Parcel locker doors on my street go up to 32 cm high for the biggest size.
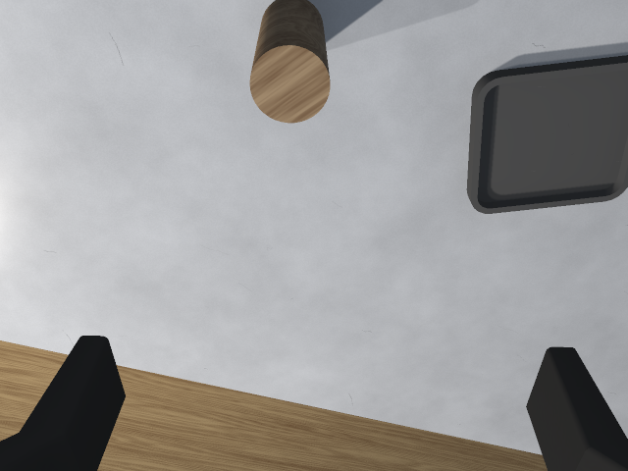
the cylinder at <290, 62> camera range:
22 cm
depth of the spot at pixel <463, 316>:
41 cm
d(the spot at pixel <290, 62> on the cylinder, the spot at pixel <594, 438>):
17 cm
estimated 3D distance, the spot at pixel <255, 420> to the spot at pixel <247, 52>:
158 cm
